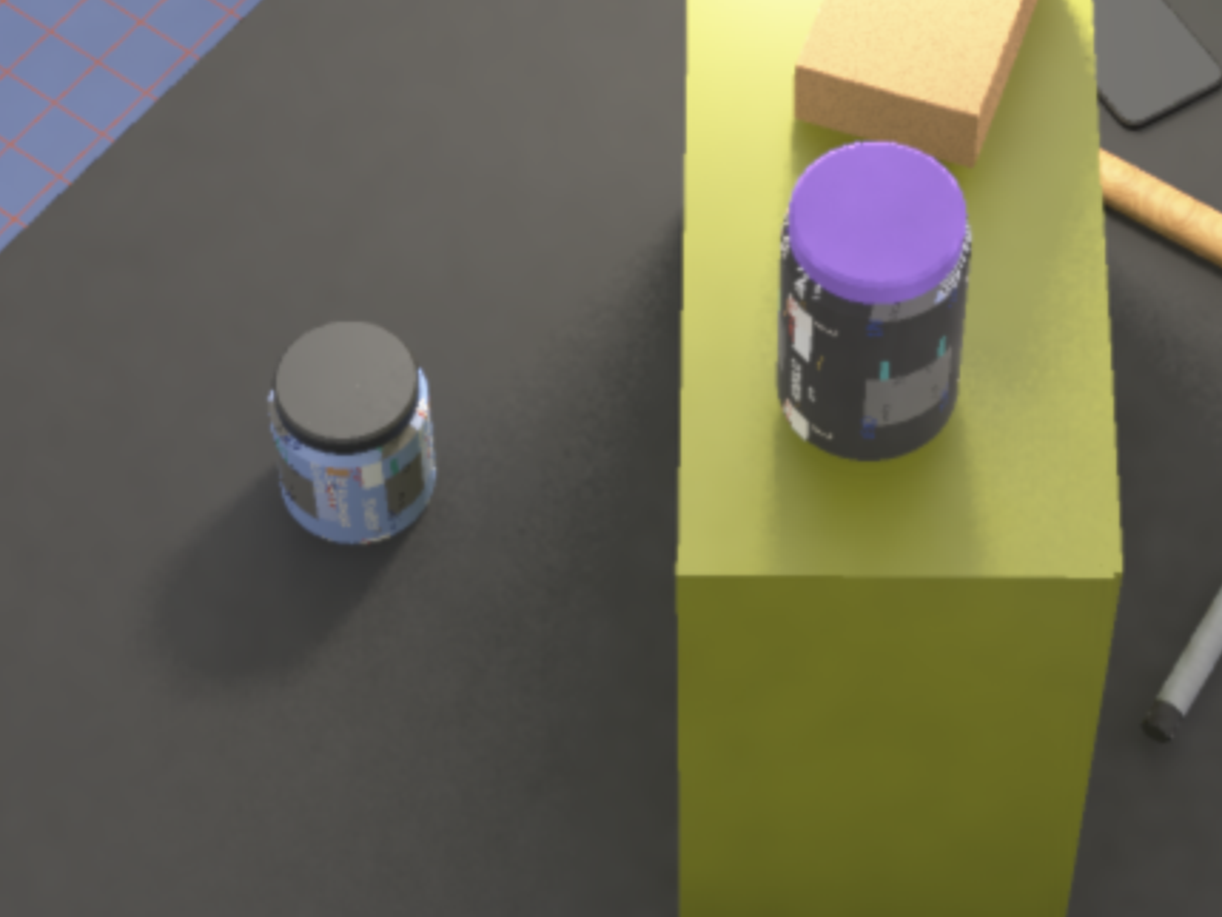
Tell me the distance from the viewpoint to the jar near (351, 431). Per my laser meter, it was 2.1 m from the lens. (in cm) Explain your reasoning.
Distance ≈ 210.0 cm (given)
There's nothing to calculate: the depth is 210.0 cm.
